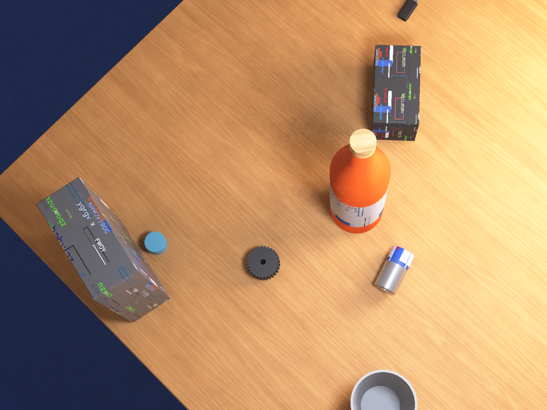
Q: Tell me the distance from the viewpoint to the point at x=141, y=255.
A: The depth is 126.7 cm.
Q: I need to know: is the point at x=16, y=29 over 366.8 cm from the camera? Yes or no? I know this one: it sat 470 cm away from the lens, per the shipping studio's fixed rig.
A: Yes.
